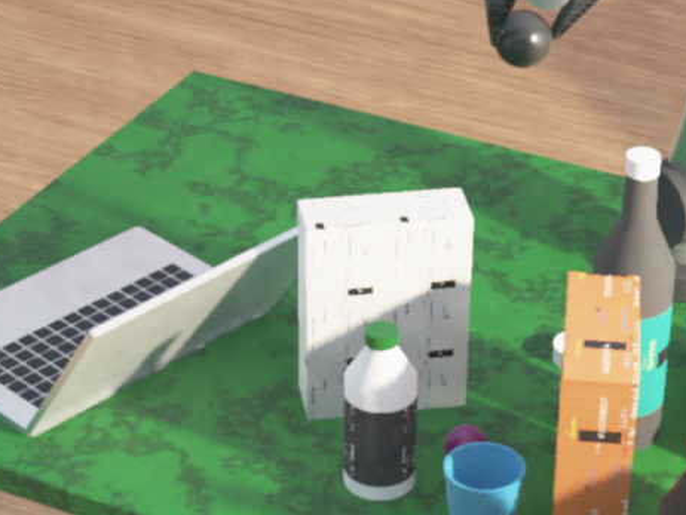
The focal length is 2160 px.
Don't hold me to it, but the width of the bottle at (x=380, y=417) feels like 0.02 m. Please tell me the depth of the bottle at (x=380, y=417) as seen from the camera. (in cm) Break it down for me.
Physical size ≈ 6.4 cm
Edges: (345, 410), (416, 410)
Size in pixels = 416 − 345 = 71 px
Distance = focal length × physical size ÷ size in pixels = 2160 × 6.4 ÷ 71 = 194.7 cm
